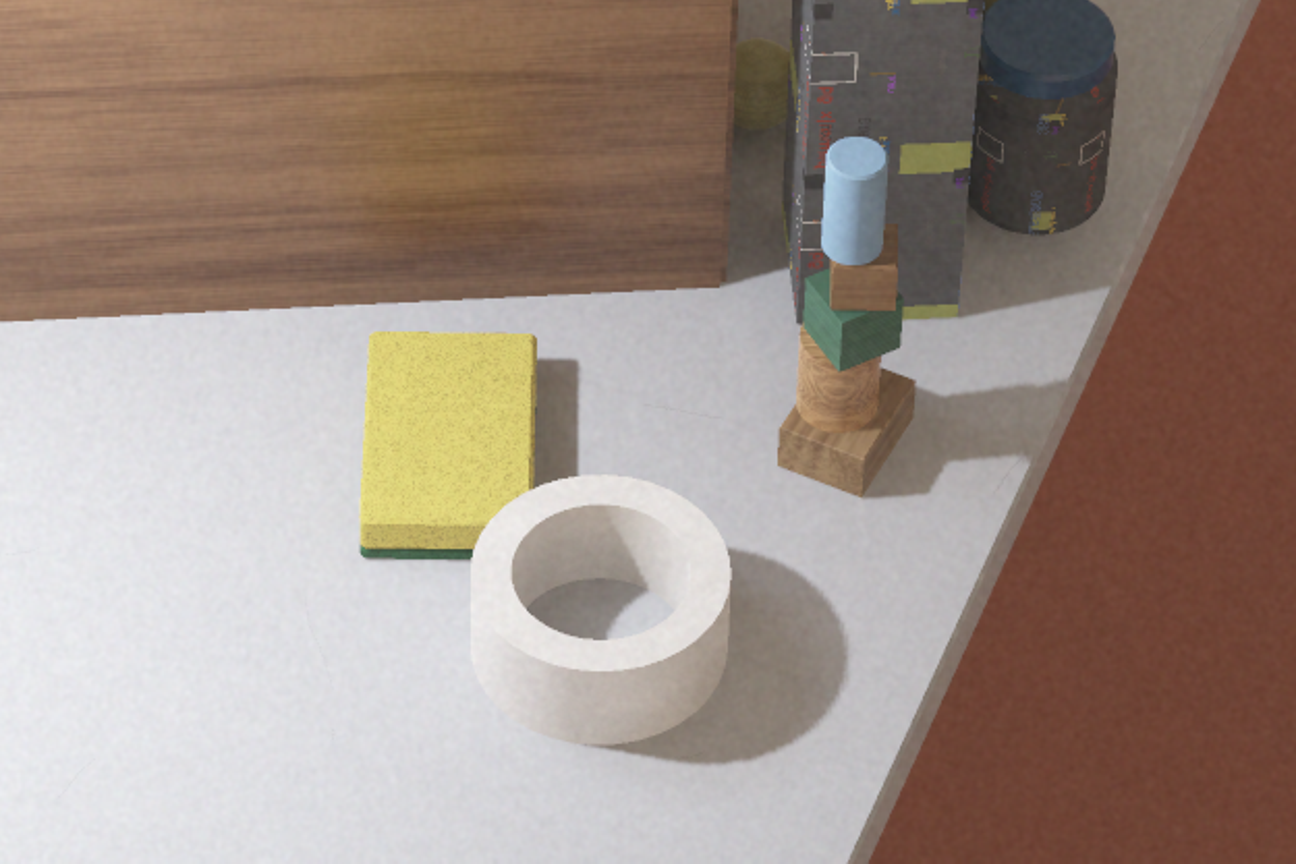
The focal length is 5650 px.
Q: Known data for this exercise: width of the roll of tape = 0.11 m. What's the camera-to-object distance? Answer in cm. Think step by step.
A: True size ≈ 11.0 cm (as stated)
Endpoints: (471, 610), (728, 610)
Size in pixels = 728 - 471 = 257 px
Distance from the camera = focal length * true size / size in pixels = 5650 * 11.0 / 257 = 241.8 cm
